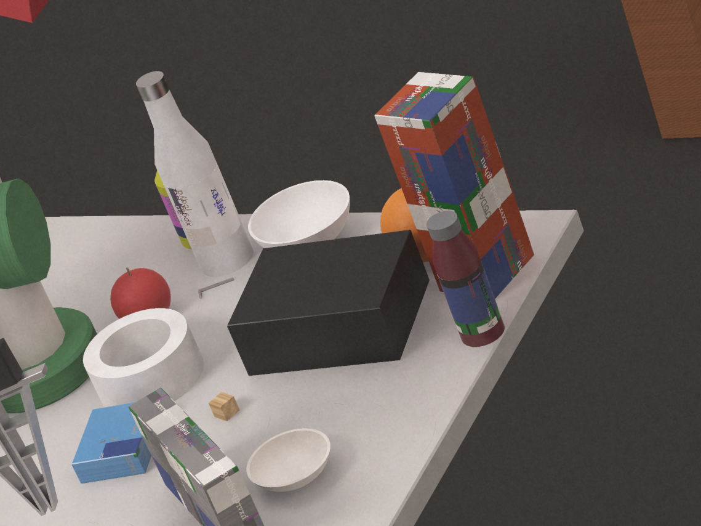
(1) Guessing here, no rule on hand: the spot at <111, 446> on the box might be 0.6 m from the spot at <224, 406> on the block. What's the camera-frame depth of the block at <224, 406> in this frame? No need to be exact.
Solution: 2.3 m
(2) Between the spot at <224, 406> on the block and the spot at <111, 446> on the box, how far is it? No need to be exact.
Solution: 0.1 m
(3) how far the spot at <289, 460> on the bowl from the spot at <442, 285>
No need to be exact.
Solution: 0.2 m
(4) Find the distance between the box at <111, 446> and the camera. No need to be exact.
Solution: 2.3 m
